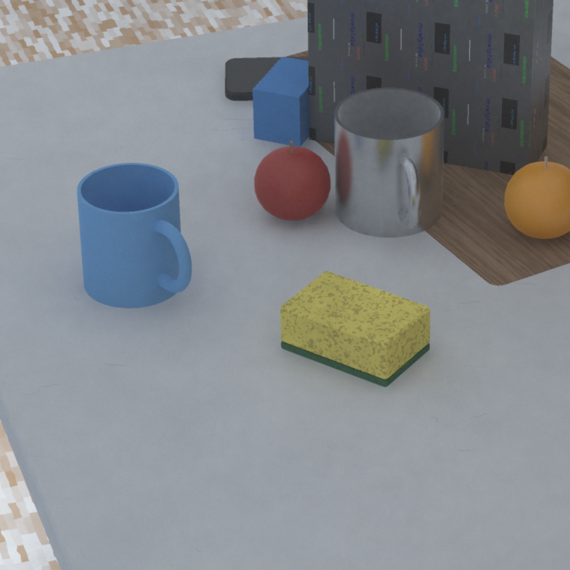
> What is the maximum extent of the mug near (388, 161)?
13 cm
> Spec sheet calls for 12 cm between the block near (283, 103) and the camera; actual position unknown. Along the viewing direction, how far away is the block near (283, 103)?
213 cm
